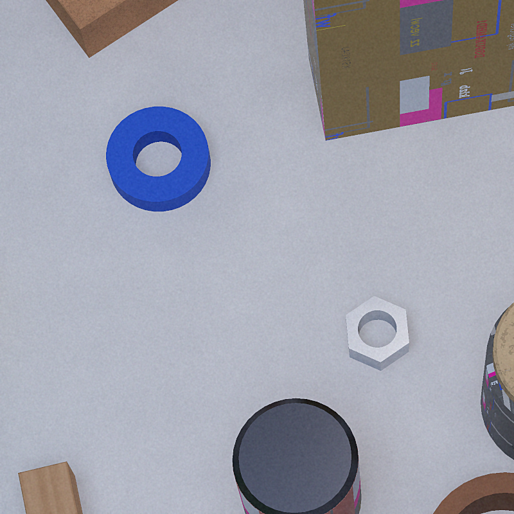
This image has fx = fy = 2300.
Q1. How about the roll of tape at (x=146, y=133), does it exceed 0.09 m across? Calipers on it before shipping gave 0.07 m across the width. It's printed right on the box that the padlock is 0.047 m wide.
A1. no

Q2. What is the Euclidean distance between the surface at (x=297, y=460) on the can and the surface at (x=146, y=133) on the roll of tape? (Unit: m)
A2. 0.3 m

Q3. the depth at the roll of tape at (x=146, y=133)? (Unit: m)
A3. 1.59 m

